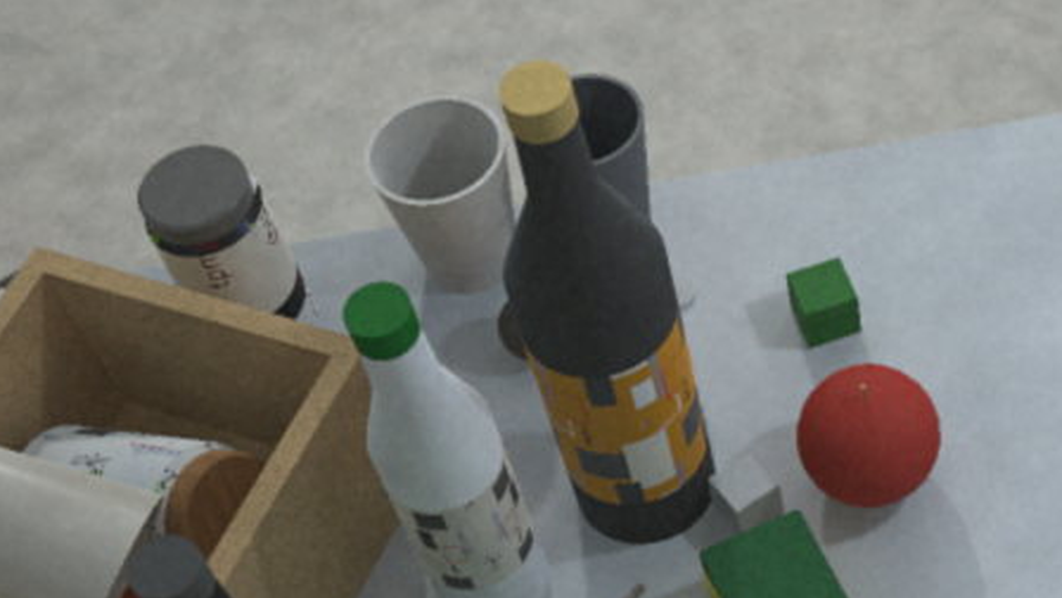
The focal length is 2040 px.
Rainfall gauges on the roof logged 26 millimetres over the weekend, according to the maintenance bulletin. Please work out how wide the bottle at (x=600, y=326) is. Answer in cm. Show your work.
Depth ≈ 92.2 cm
Edges: (518, 327), (671, 276)
Size in pixels = √((671 − 518)² + (327 − 276)²) = 161 px
Physical size = depth × size in pixels ÷ focal length = 92.2 × 161 ÷ 2040 = 7.3 cm
